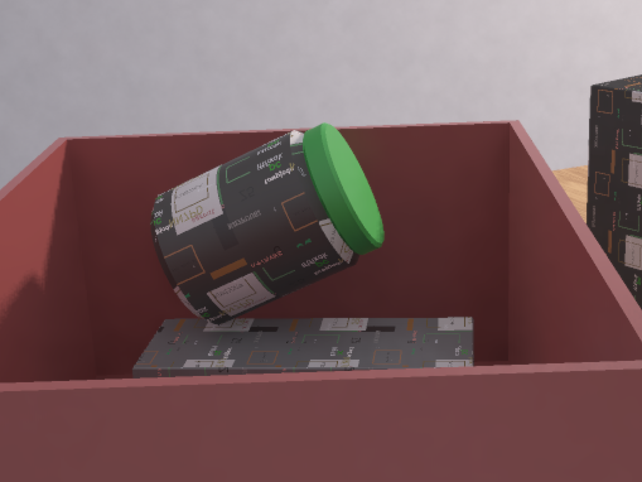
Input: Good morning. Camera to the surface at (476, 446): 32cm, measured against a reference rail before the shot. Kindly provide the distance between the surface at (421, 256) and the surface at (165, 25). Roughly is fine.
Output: roughly 210cm
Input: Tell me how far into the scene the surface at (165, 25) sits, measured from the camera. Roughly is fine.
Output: roughly 265cm
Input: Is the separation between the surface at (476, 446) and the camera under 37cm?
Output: yes
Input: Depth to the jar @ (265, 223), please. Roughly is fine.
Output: roughly 54cm
